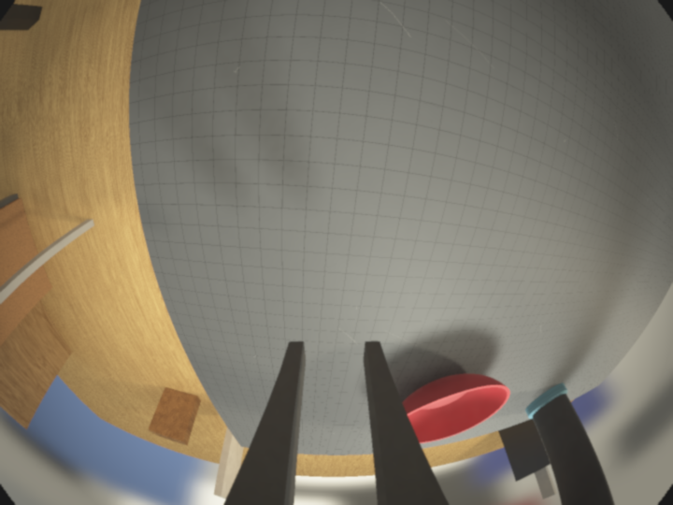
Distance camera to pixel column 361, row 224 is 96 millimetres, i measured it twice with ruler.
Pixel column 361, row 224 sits 96 millimetres from the camera.
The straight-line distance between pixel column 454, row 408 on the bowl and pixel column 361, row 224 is 183 millimetres.
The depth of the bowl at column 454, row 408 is 170 millimetres.
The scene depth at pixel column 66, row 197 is 551 millimetres.
